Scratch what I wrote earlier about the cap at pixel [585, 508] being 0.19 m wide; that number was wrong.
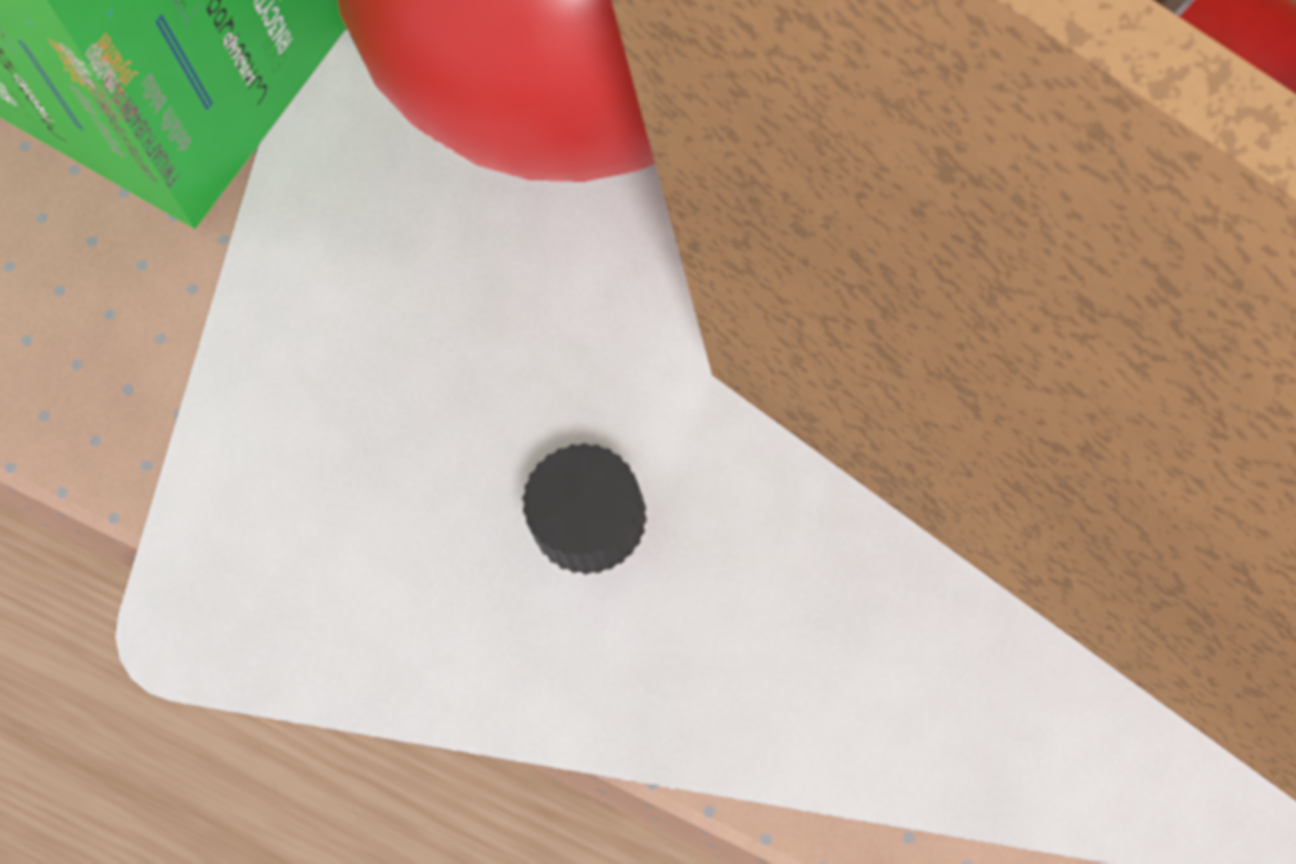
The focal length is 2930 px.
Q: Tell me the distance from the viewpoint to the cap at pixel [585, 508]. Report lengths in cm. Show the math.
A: Real size ≈ 2.0 cm
Endpoints: (532, 535), (637, 482)
Size in pixels = √((637 - 532)² + (535 - 482)²) = 118 px
Distance from the camera = focal length · real size / size in pixels = 2930 · 2.0 / 118 = 49.7 cm
